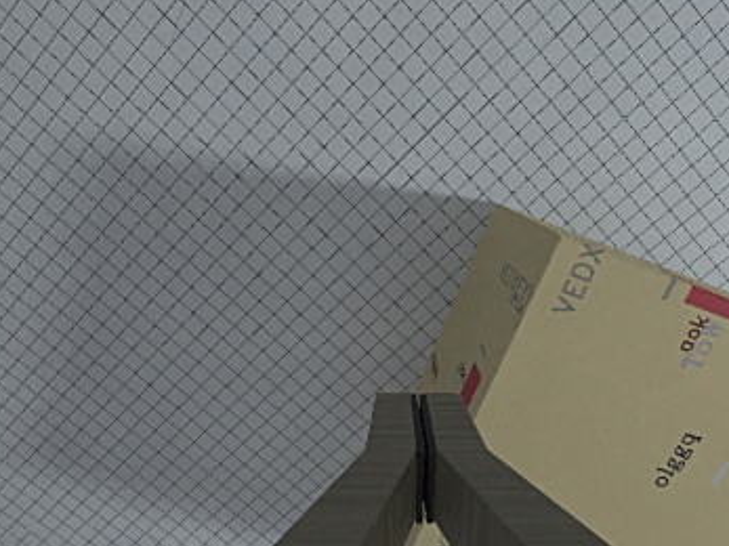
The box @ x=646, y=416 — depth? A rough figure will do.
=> 7 in.
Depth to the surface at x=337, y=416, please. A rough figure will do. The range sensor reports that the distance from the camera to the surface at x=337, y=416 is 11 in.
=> 11 in.
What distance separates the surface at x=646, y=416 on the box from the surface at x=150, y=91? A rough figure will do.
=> 10 in.
